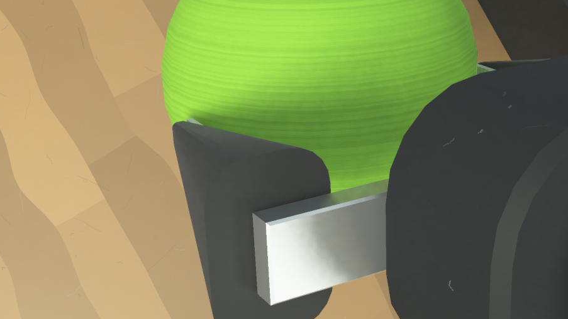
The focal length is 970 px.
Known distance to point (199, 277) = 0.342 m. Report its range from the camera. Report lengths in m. The scene depth at point (199, 277) is 0.342 m.
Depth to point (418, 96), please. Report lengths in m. The camera sees point (418, 96) at a depth of 0.159 m.
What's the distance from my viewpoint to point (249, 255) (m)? Point (249, 255) has a depth from the camera of 0.12 m.
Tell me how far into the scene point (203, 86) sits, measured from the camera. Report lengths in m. The z-distance from the camera to point (203, 86) is 0.163 m.
